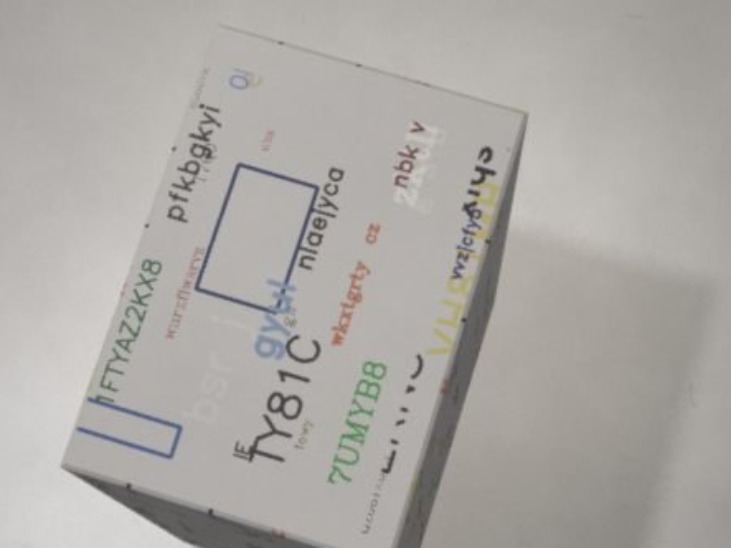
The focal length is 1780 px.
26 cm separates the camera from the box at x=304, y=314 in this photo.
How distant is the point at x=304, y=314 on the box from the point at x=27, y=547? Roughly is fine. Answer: approx. 15 cm
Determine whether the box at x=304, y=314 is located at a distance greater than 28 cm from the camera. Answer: no
